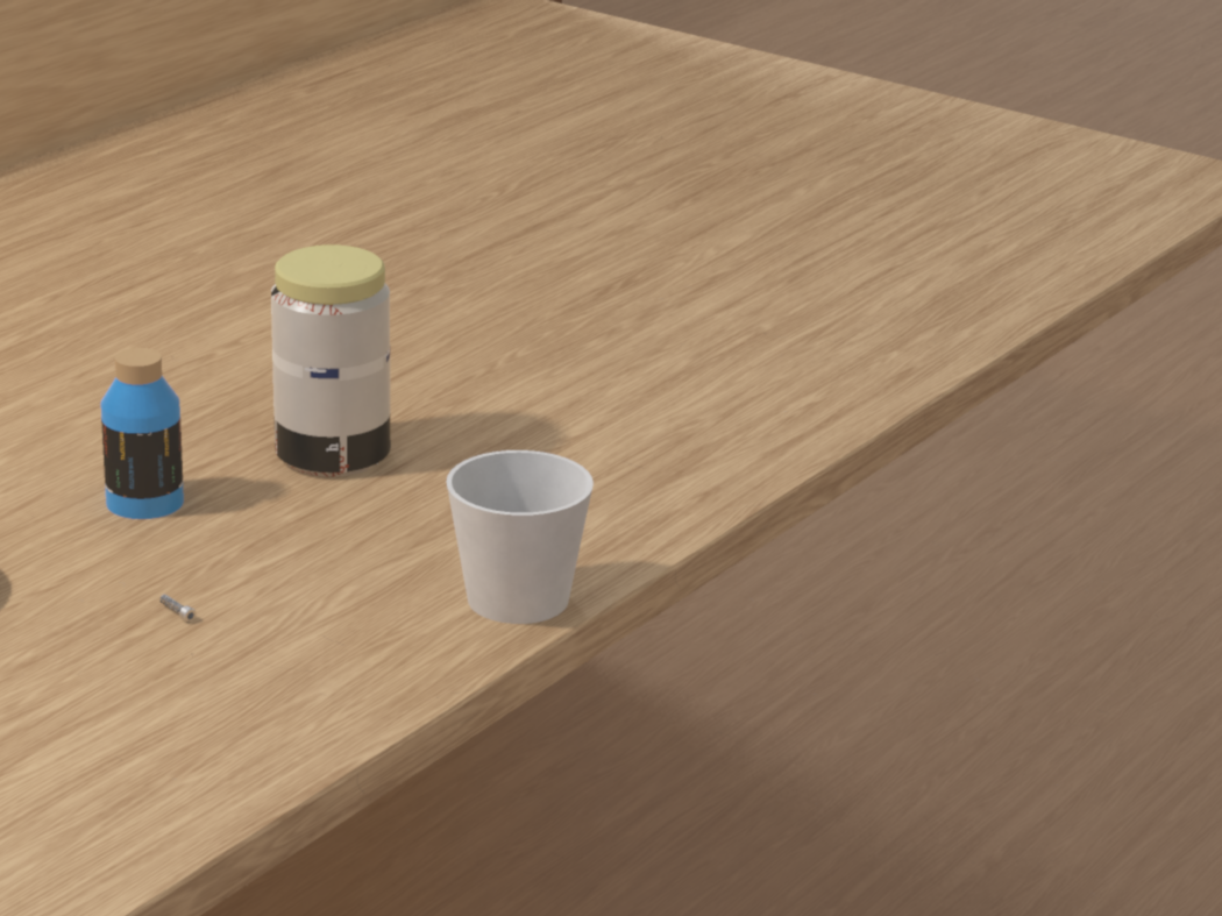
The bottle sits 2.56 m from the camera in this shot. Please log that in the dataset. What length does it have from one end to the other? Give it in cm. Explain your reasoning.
Distance from the camera = 256.0 cm (from the question)
Opposite edges: (138, 348), (145, 518)
Apparent size = √((145 - 138)² + (518 - 348)²) = 170 px
Focal length ≈ 2930 px
Actual size = distance from the camera · apparent size / focal length = 256.0 · 170 / 2930 = 14.9 cm
